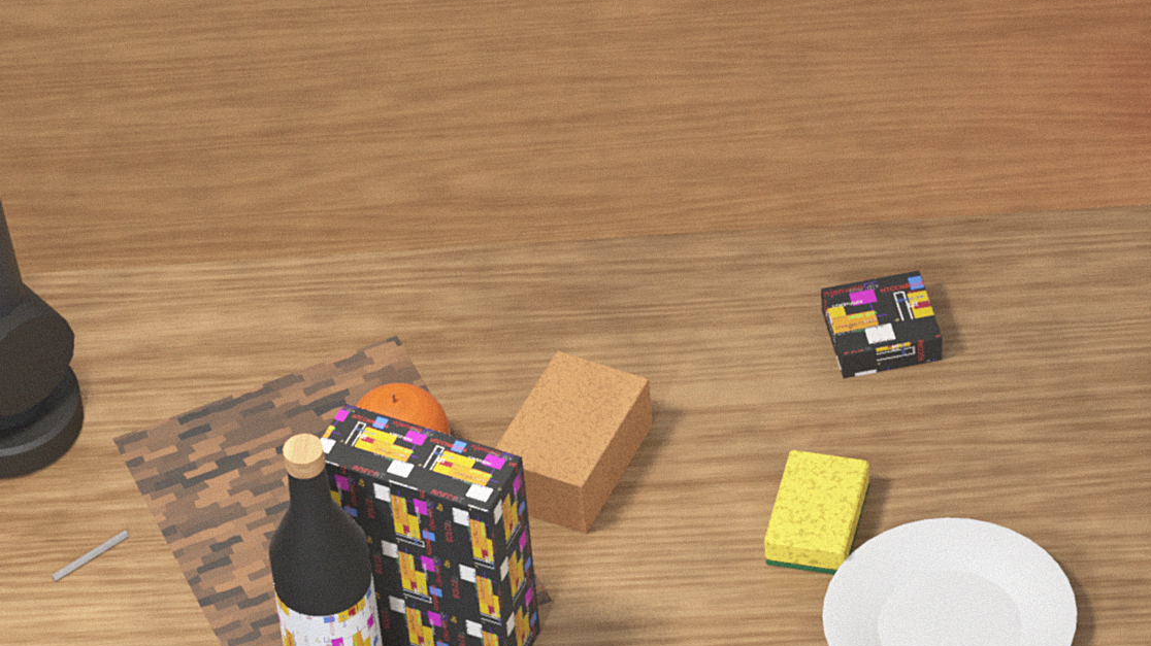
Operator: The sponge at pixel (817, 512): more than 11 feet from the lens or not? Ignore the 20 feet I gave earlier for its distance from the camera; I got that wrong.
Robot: Yes.
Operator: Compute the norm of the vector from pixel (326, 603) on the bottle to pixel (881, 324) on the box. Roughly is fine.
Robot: Approx. 2 feet.
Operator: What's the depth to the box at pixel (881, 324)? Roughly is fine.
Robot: Approx. 14 feet.
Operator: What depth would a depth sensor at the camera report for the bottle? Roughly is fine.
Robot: Approx. 13 feet.
